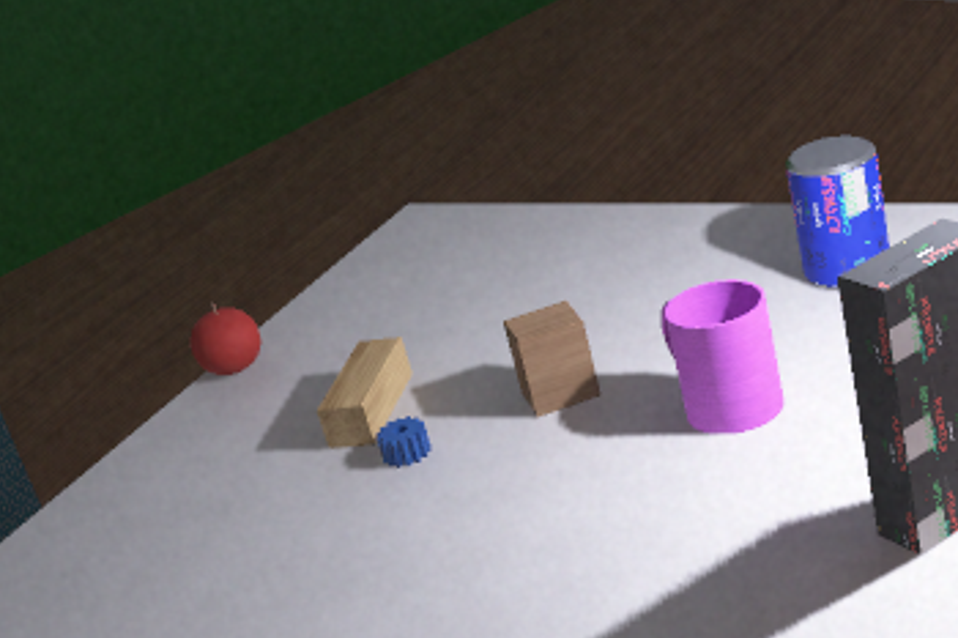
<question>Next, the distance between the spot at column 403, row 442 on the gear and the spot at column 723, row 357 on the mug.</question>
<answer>0.266 meters</answer>
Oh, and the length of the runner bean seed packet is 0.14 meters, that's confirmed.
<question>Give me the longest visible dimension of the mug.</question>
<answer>0.118 meters</answer>
